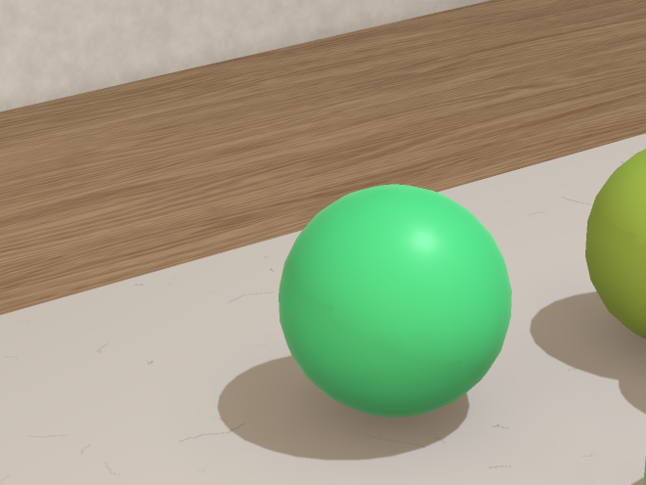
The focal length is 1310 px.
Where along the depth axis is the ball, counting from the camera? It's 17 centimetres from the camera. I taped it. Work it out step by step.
Depth = 17.0 cm (as stated)
Answer: 17.0 cm
